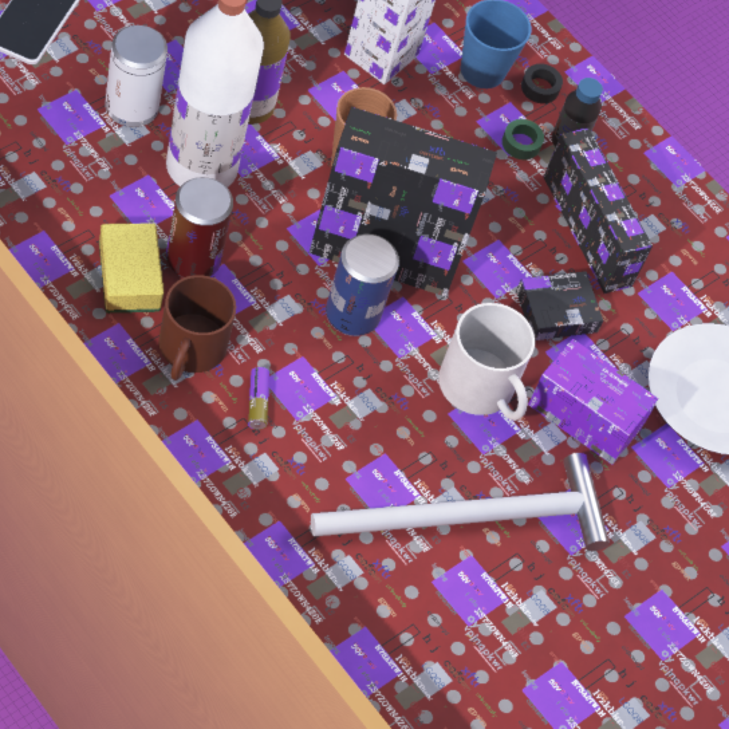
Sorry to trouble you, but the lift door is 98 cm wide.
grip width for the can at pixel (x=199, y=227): 6 cm
